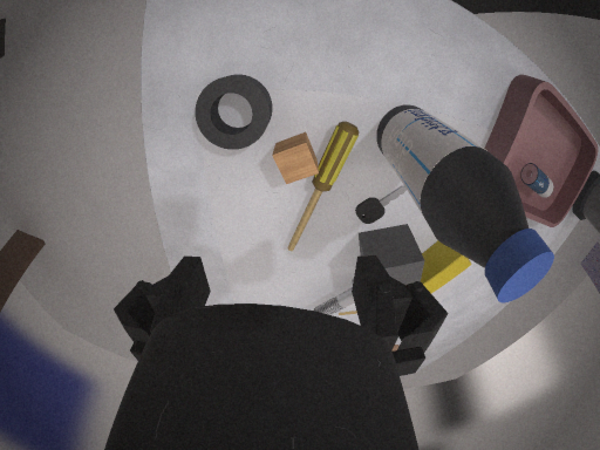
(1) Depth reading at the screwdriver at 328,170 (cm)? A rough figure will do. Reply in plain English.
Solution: The depth is 18 centimeters.
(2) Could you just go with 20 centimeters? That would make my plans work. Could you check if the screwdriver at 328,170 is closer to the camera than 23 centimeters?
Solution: Yes
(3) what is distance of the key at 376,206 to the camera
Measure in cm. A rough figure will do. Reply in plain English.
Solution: 22 centimeters, roughly.
